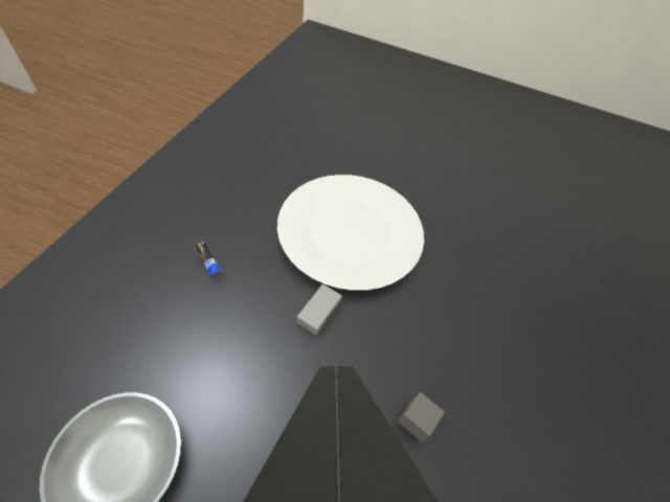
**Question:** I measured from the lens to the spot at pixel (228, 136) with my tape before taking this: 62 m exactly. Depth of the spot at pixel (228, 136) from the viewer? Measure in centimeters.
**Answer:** I think there's been a mix-up: it looks like 61.7 cm, not 62 m.

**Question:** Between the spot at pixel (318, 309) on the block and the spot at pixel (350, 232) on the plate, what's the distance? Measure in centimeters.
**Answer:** 13.2 cm

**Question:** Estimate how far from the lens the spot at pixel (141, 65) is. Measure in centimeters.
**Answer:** 229.9 cm

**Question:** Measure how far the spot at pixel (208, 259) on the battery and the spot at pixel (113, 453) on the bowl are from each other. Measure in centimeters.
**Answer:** 21.3 cm

